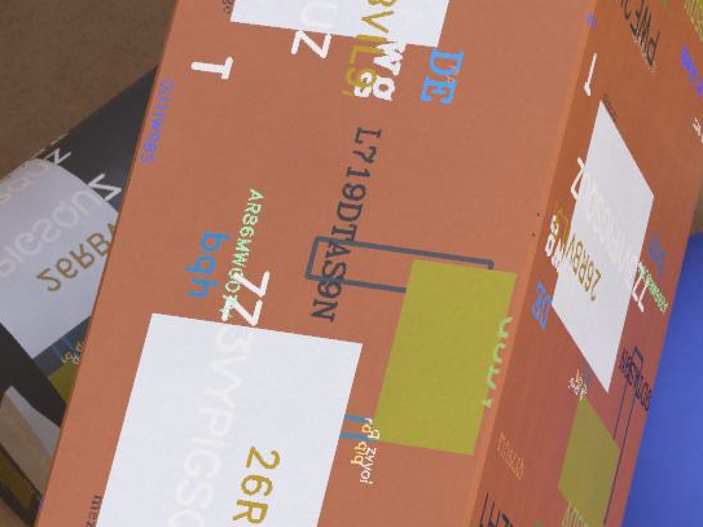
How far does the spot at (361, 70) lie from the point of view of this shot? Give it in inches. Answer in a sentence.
That's 28.5 in.
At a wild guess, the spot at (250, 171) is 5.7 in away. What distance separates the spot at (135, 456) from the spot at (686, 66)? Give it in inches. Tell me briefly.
About 4.6 in, straight-line.
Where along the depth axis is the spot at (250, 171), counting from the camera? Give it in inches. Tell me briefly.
28.4 in.
